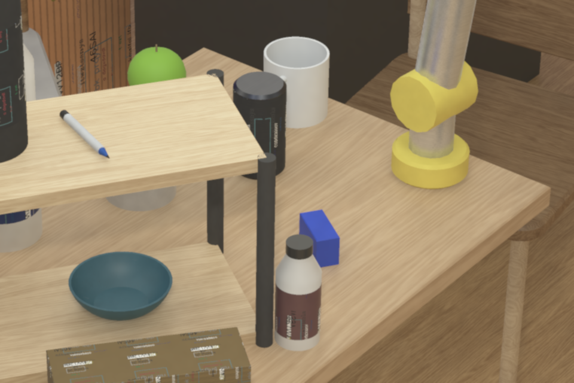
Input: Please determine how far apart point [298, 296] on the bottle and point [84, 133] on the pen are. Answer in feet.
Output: approximately 1 foot
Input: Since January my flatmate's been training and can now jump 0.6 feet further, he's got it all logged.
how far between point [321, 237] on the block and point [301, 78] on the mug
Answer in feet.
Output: approximately 1 foot
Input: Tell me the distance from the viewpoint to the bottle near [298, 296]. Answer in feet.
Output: approximately 8 feet
